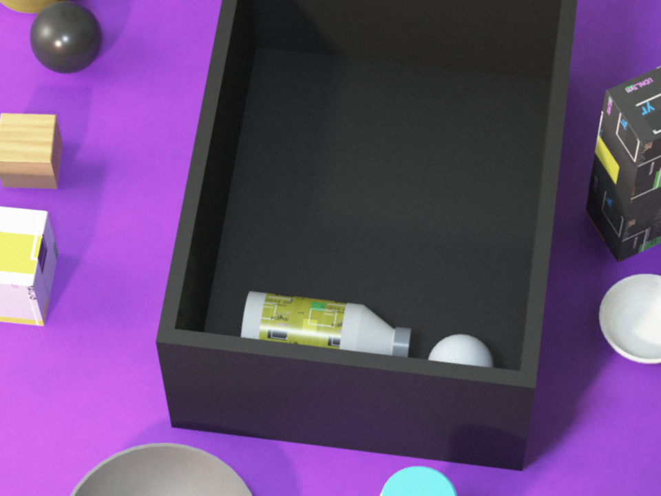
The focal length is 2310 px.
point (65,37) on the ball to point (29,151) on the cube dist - 0.12 m.
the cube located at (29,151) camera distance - 2.04 m.
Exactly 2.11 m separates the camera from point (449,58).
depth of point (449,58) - 2.11 m.
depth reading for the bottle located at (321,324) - 1.94 m.
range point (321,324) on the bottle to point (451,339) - 0.11 m.
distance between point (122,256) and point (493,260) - 0.33 m.
